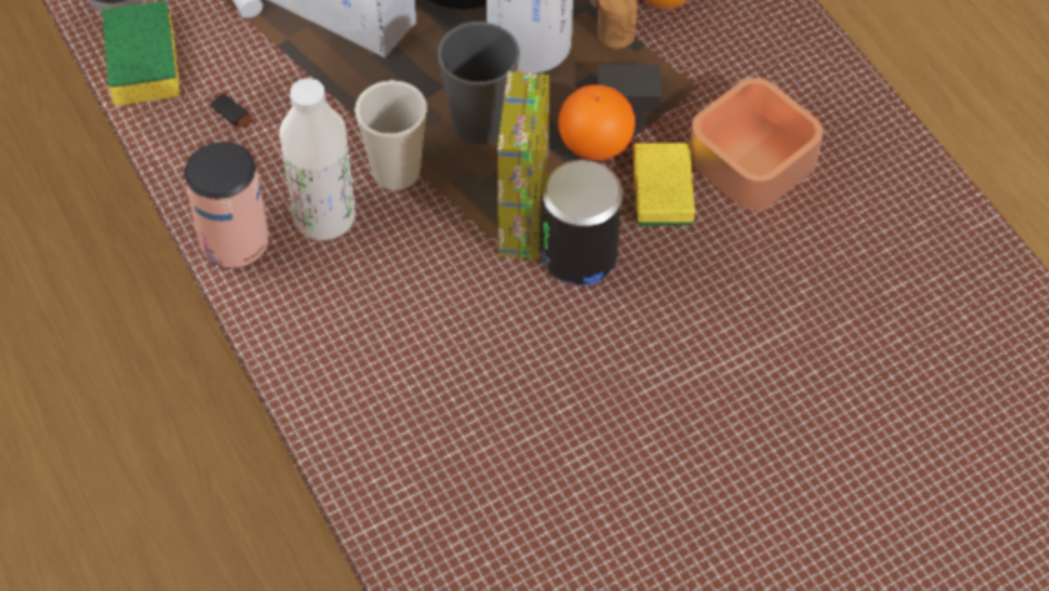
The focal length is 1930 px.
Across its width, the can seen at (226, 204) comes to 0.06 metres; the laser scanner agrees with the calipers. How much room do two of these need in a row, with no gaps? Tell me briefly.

It works out to 0.12 metres.

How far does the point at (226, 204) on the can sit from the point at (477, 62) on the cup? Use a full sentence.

As the crow flies, the point at (477, 62) on the cup to the point at (226, 204) on the can is 0.3 metres.

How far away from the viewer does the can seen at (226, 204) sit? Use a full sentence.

The range from the camera to the can seen at (226, 204) is 1.69 metres.

